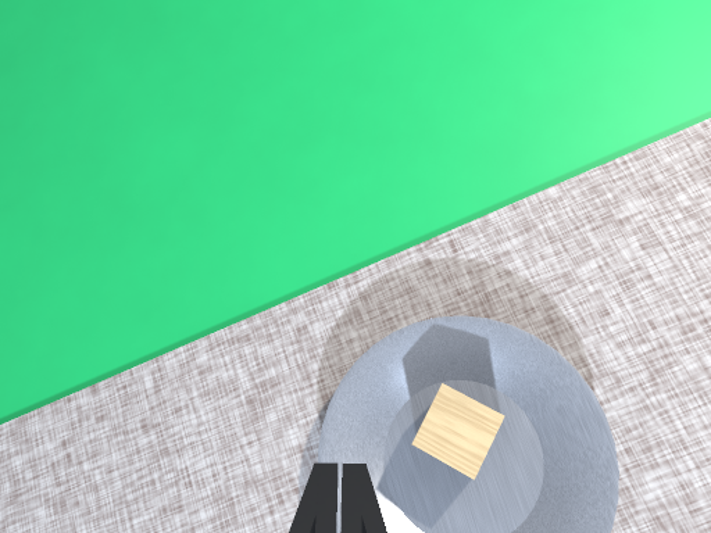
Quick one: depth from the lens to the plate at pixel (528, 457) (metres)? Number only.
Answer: 0.311
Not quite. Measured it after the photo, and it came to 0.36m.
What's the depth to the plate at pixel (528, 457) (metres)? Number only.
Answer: 0.36
